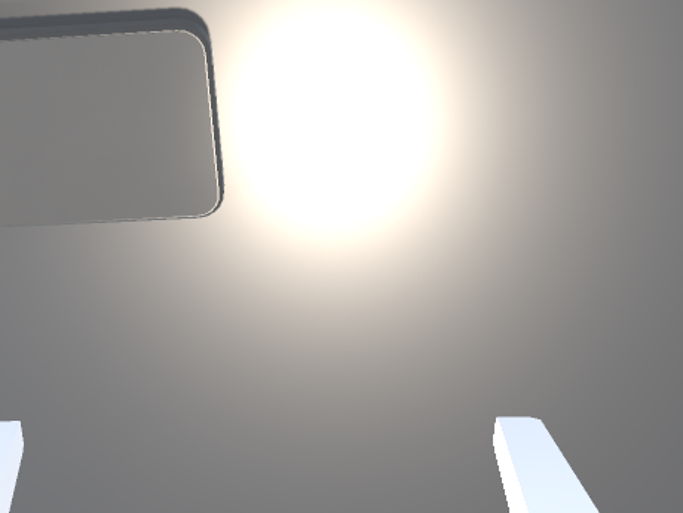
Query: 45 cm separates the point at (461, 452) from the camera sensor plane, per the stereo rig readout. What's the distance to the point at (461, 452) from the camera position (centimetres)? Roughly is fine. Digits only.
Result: 45
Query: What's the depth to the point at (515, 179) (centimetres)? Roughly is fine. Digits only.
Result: 39
